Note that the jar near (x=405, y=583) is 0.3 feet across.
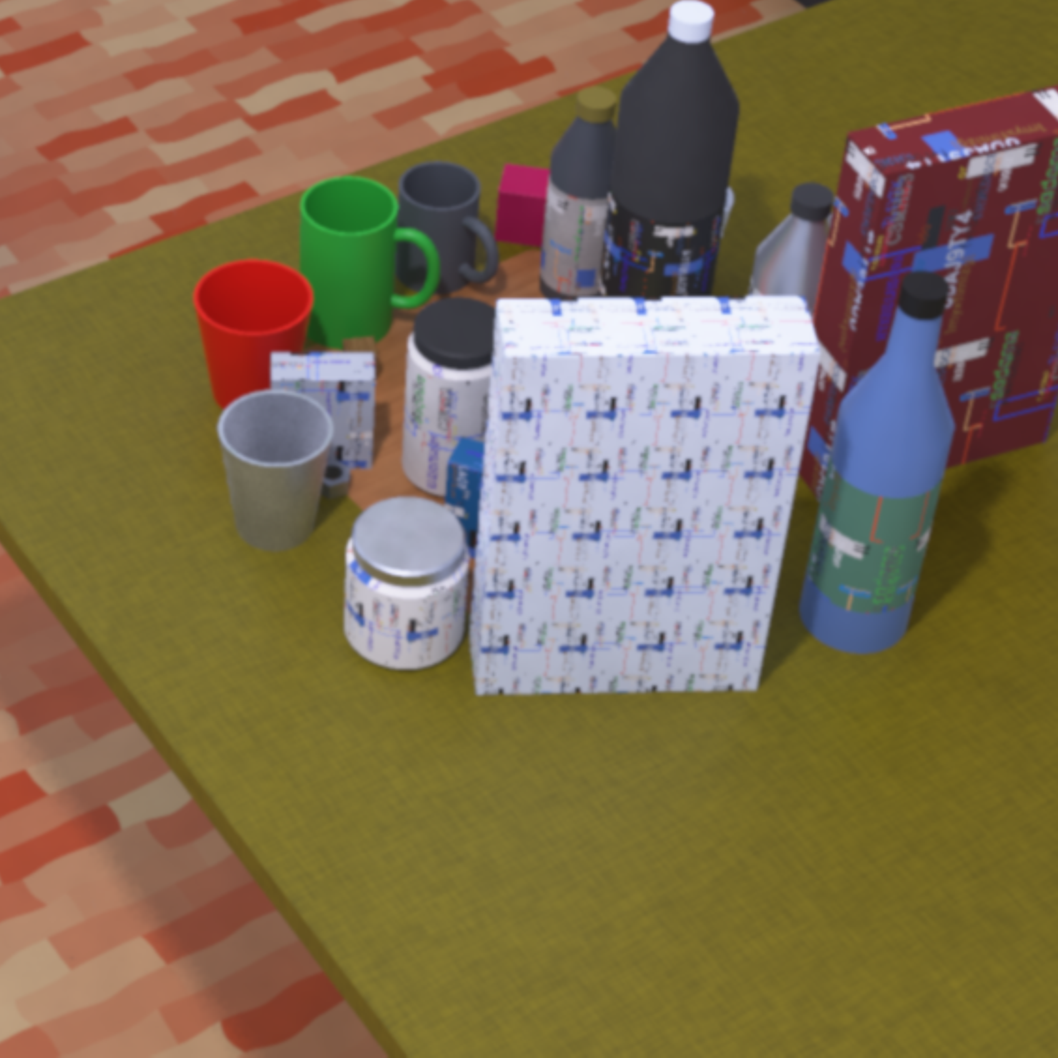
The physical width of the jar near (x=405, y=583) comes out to 0.3 feet.
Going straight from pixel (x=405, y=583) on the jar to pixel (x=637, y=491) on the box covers 0.7 feet.
